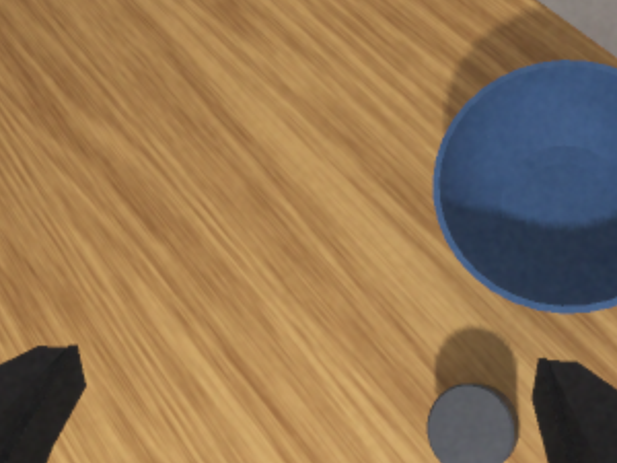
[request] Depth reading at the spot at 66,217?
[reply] about 43.1 cm
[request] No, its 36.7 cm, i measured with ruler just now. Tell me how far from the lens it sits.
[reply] 36.7 cm
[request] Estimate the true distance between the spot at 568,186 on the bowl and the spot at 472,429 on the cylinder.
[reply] about 10.5 cm
